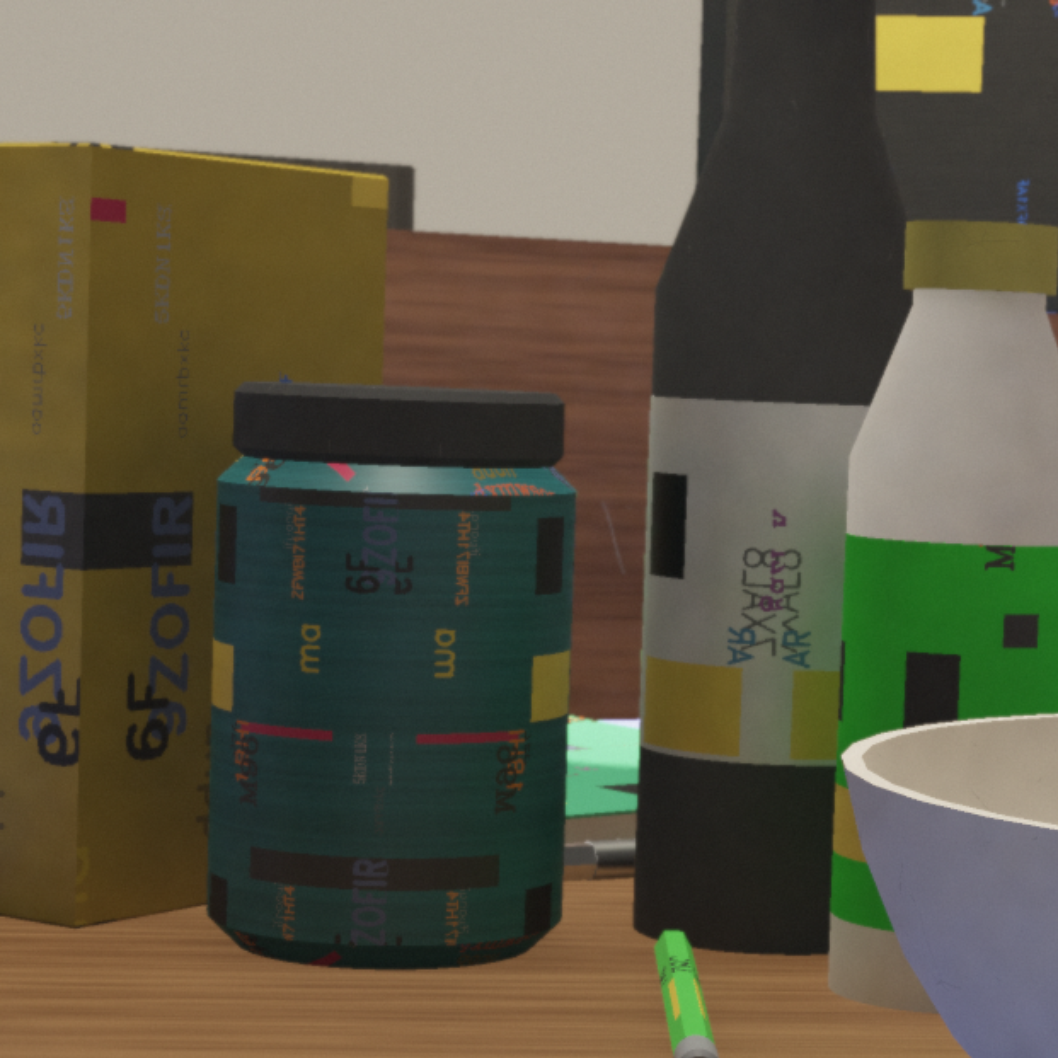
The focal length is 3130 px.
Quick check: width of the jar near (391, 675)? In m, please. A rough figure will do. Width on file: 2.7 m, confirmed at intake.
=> That 2.7 m doesn't fit this picture. I'd estimate 0.07 m.
